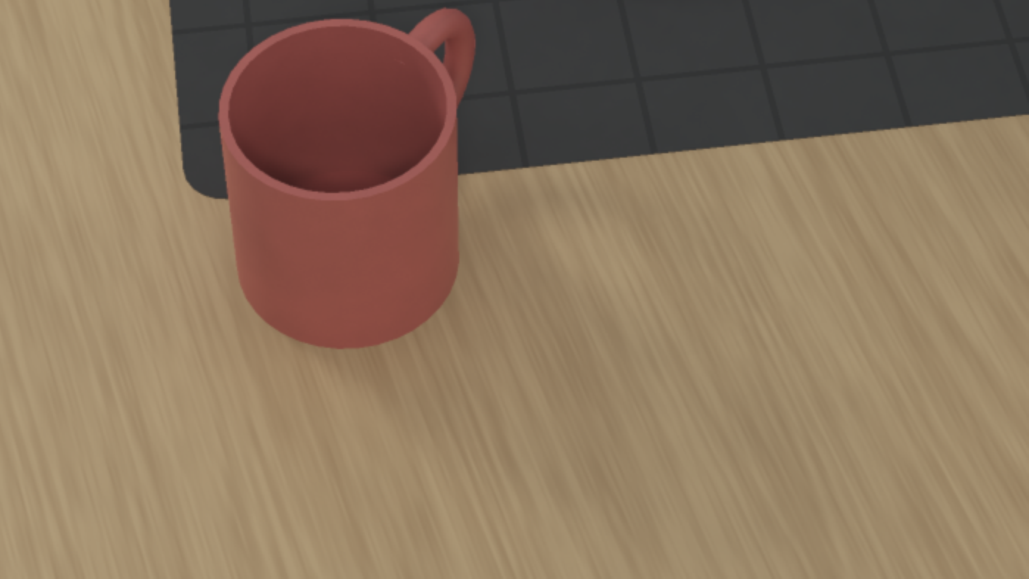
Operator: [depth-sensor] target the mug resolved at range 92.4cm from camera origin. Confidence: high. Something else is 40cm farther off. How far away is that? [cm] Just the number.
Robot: 132.4
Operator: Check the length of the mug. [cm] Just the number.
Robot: 10.7
